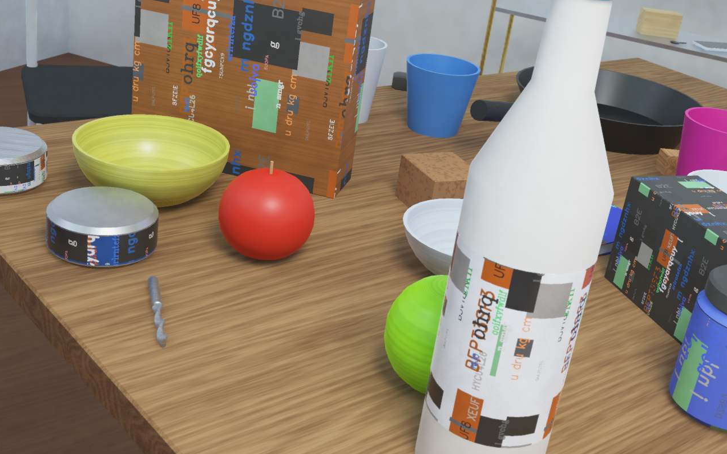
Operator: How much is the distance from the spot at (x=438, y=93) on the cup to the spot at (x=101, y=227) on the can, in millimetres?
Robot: 481 mm
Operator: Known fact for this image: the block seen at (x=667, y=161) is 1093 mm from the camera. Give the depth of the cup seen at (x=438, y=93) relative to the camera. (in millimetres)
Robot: 1081 mm
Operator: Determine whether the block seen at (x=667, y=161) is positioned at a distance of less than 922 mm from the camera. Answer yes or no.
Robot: No
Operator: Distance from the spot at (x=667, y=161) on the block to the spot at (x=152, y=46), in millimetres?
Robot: 583 mm
